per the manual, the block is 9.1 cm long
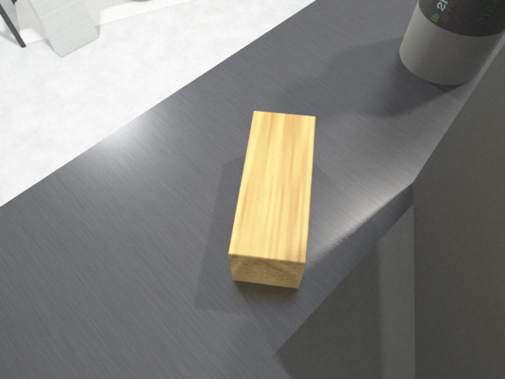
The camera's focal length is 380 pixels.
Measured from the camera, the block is 17.8 cm away.
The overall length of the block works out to 9.1 cm.
